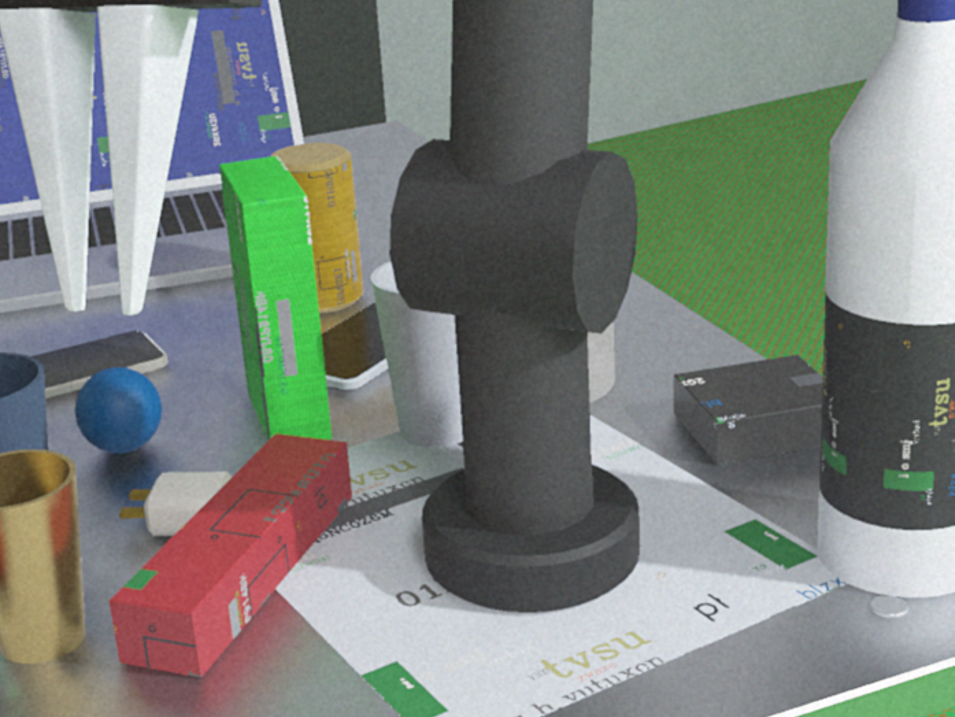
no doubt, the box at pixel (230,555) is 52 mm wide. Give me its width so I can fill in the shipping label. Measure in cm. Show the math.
Actual size ≈ 5.2 cm (given)
No estimate is needed, so the answer is 5.2 cm.
